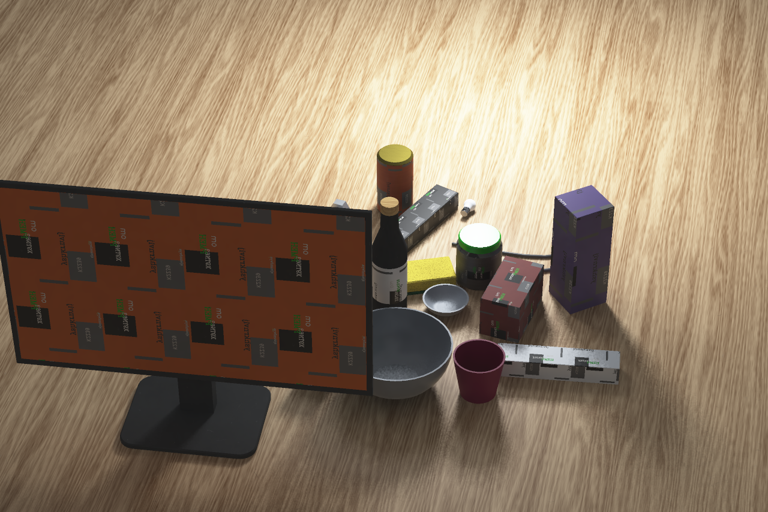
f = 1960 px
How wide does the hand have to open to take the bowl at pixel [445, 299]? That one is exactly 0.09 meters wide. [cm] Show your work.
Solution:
Physical span = 9.0 cm (your figure)
Answer: 9.0 cm
